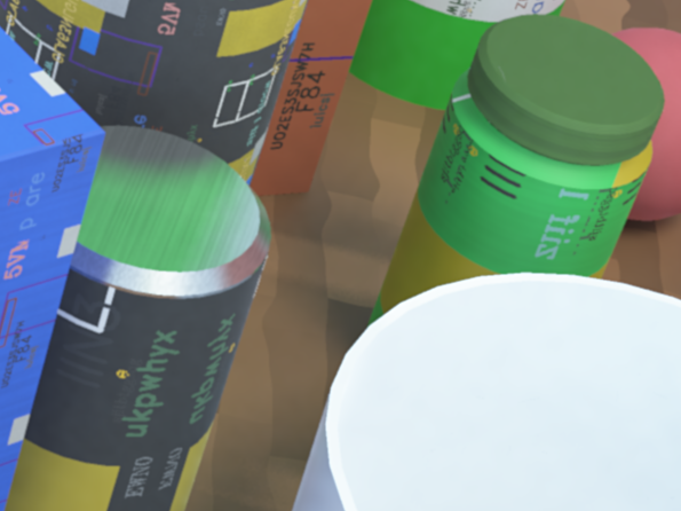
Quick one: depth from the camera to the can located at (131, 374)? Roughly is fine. Approximately 68 cm.
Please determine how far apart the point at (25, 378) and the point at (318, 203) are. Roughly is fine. Approximately 28 cm.
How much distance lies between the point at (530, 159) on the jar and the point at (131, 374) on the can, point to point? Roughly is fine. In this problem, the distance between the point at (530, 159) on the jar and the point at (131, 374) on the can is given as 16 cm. 16 cm.
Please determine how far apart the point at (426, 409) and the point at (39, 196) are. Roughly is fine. Approximately 20 cm.
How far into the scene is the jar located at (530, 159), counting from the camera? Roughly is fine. Approximately 80 cm.
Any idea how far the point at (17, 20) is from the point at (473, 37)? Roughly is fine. Approximately 27 cm.
